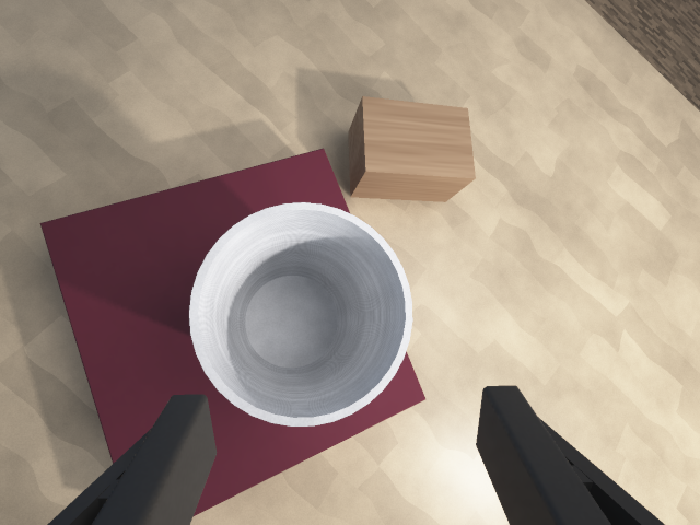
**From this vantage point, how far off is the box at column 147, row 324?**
206 mm.

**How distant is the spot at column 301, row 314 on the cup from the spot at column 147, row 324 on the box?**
83 mm.

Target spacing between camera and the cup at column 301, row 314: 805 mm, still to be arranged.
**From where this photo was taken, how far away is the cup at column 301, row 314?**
221 mm.

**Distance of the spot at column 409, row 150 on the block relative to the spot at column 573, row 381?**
225 mm.

